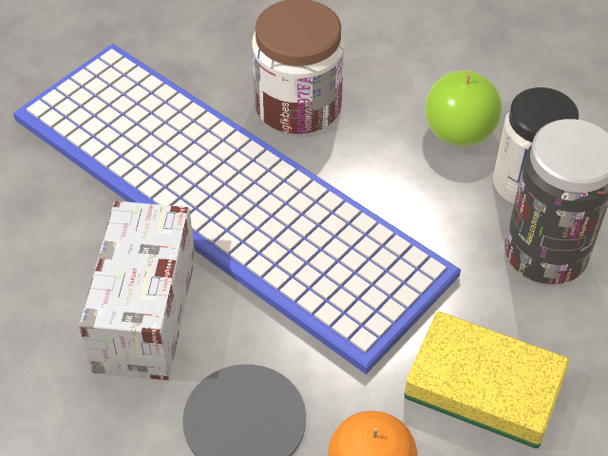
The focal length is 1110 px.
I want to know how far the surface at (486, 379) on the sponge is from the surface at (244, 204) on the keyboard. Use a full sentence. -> Measured in 3D, the distance from the surface at (486, 379) on the sponge to the surface at (244, 204) on the keyboard is 27.1 cm.
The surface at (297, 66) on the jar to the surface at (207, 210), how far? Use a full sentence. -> The segment joining the surface at (297, 66) on the jar and the surface at (207, 210) has a length of 15.3 cm.
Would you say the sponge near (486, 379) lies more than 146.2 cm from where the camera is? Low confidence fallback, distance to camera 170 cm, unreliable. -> nope
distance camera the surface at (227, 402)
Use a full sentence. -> The range from the camera to the surface at (227, 402) is 88.6 cm.
